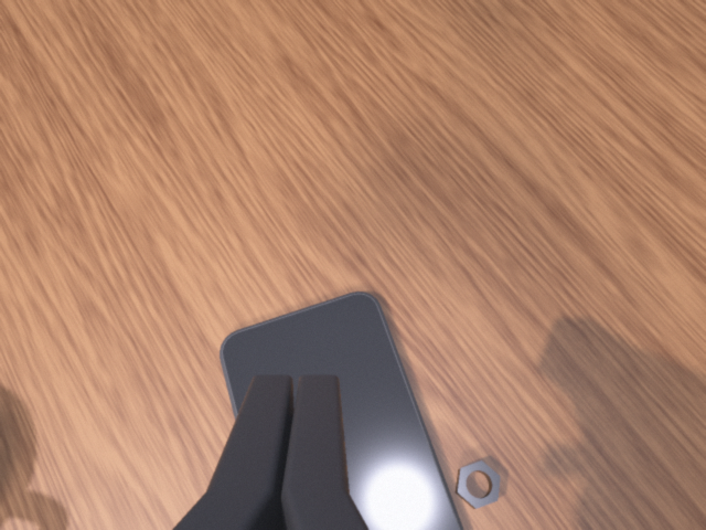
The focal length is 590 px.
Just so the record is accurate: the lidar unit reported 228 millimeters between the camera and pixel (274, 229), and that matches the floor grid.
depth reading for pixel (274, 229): 228 millimeters.
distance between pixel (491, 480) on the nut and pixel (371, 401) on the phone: 45 millimeters.
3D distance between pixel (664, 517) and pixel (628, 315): 66 millimeters.
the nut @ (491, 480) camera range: 185 millimeters.
